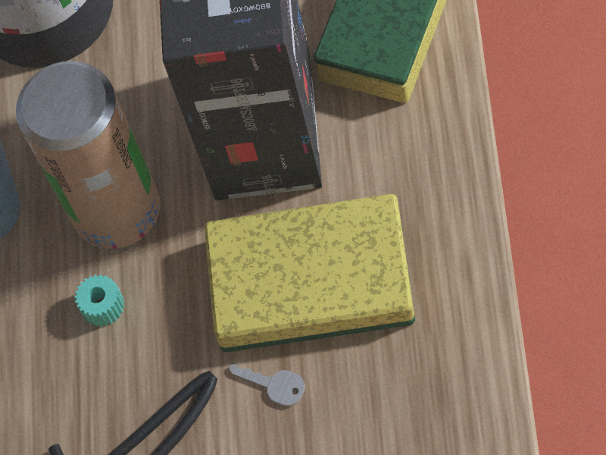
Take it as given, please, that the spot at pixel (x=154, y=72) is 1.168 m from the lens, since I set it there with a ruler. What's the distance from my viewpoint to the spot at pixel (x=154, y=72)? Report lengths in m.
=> 1.168 m
